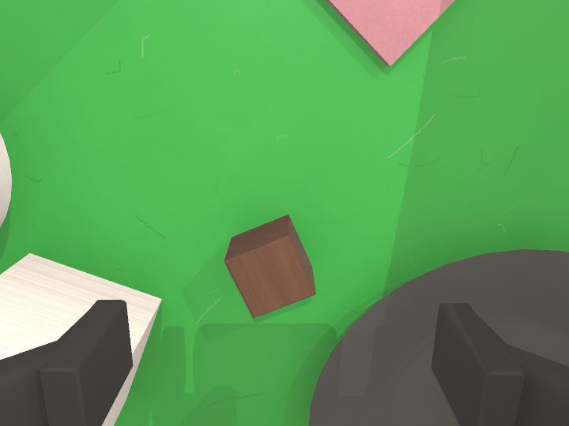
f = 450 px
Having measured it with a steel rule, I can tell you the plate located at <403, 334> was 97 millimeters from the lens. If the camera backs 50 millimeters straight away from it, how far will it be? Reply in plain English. That would be 147 millimeters.
